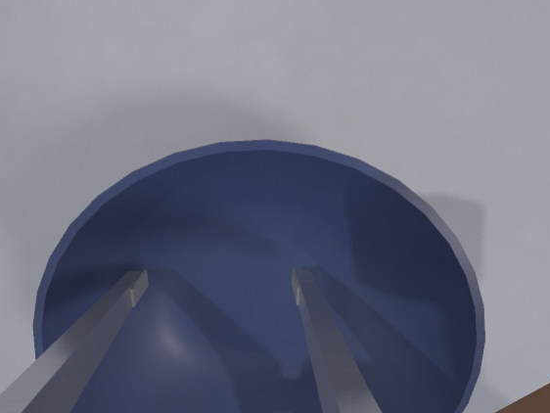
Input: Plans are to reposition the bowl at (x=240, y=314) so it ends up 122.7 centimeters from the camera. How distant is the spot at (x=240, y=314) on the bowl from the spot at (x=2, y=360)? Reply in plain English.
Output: They're about 13.8 centimeters apart.
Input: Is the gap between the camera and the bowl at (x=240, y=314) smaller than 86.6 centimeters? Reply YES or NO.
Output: YES
